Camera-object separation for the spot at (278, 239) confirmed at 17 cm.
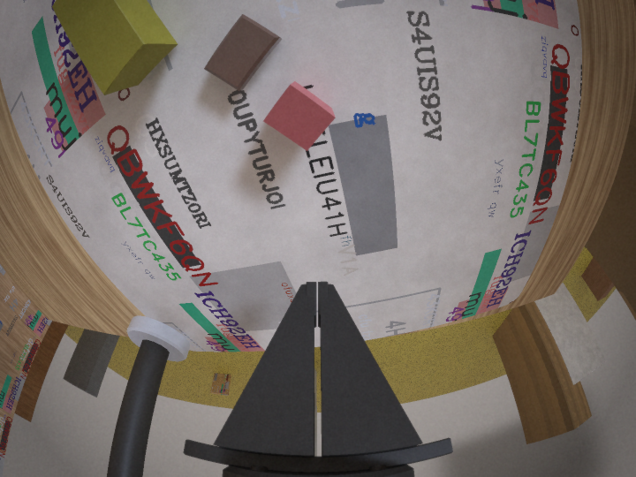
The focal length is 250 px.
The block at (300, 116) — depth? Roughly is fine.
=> 9 cm
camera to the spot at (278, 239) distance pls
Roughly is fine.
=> 17 cm
